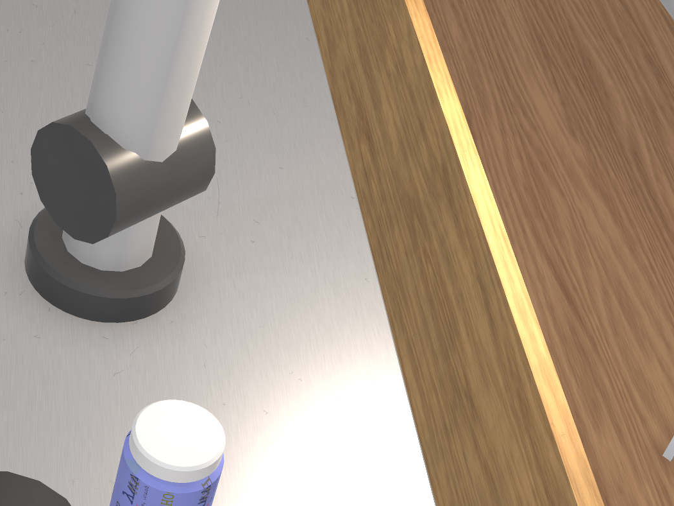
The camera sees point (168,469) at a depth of 0.931 meters.
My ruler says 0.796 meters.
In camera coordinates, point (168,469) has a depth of 0.796 meters.
